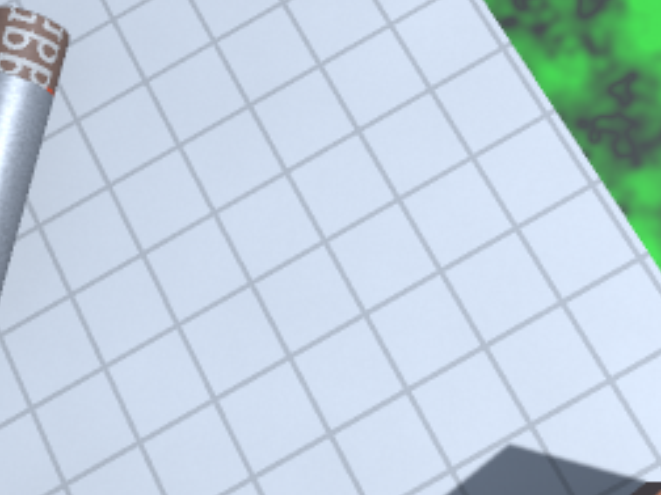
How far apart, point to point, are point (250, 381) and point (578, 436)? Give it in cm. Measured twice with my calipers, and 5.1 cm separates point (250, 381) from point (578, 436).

I get 5.1 cm.

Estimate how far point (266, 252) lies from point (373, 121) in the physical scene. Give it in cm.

Straight line: 2.8 cm.

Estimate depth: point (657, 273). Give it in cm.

The depth is 15.1 cm.

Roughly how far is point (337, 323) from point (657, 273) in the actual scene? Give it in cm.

I get 5 cm.

